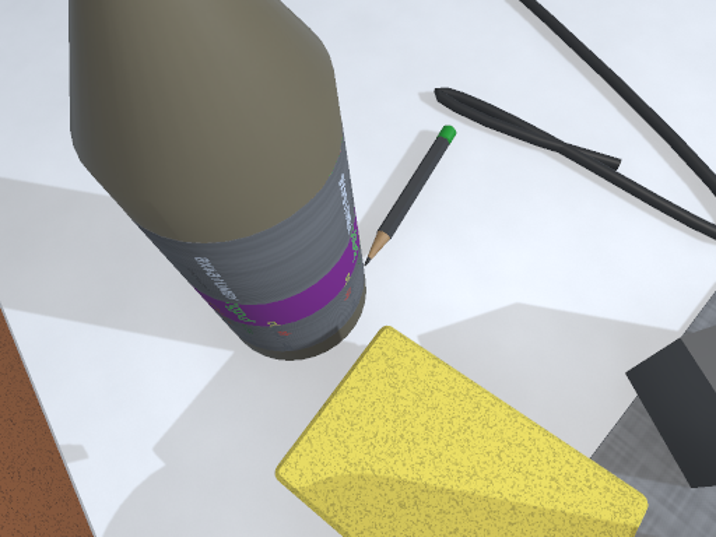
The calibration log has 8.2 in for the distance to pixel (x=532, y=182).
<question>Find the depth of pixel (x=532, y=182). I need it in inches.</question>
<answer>From what you told me, 8.2 in.</answer>
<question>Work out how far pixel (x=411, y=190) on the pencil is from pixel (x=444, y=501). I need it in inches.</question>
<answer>4.6 in</answer>
